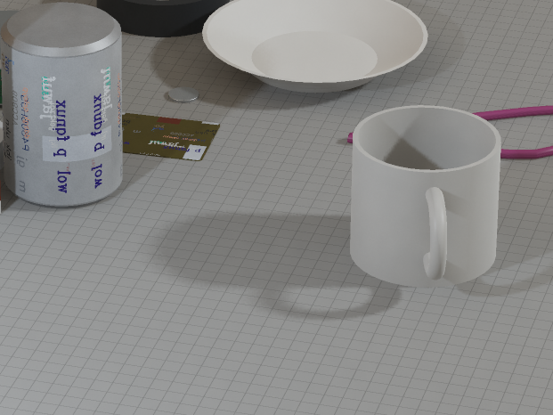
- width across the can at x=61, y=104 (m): 0.07
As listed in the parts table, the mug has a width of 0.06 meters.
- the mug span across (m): 0.06
